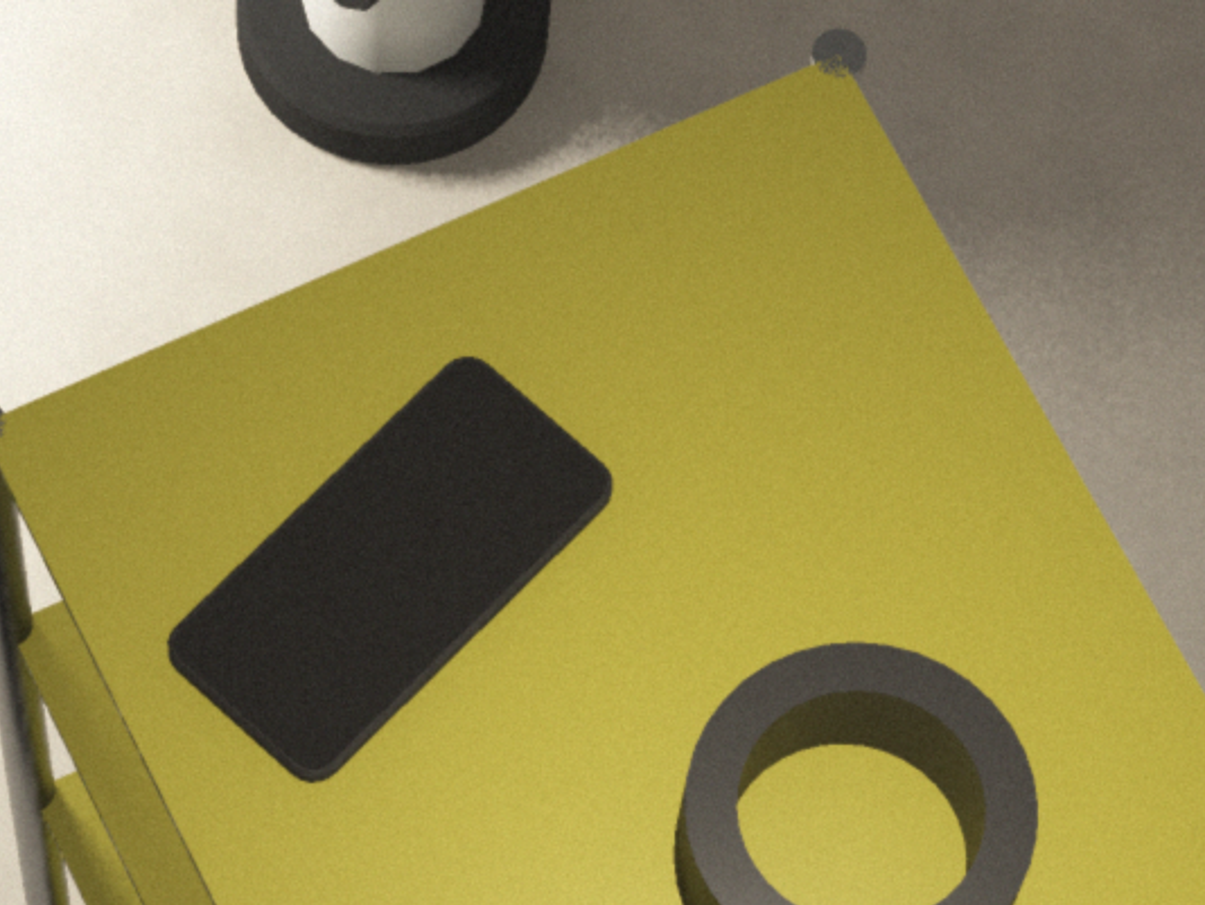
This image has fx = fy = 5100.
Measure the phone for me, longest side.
Estimated 0.14 m.
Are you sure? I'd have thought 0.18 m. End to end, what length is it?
It measures roughly 0.14 m.
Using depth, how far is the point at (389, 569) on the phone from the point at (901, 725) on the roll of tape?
About 0.17 m apart.
